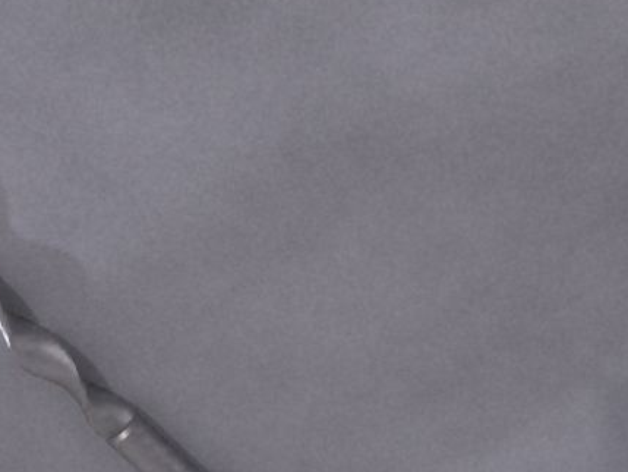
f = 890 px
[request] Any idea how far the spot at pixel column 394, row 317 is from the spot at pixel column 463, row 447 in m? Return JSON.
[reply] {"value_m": 0.038}
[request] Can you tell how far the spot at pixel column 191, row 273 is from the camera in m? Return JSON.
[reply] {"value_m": 0.16}
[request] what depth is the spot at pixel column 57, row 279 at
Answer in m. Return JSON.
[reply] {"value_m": 0.16}
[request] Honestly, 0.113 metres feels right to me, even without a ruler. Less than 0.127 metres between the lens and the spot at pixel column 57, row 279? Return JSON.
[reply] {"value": false}
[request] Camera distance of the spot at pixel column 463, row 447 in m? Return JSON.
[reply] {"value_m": 0.185}
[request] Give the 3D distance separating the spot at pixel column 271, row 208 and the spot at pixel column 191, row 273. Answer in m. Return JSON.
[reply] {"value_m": 0.02}
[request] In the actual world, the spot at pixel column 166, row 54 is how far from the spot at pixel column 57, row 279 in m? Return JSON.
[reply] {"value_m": 0.048}
